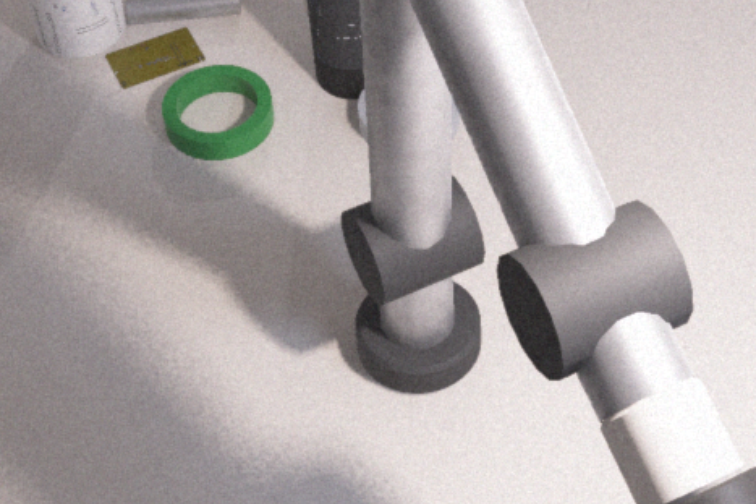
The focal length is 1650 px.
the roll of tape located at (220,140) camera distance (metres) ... 1.5
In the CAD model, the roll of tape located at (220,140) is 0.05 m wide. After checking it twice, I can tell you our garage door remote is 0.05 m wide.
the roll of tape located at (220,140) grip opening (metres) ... 0.05
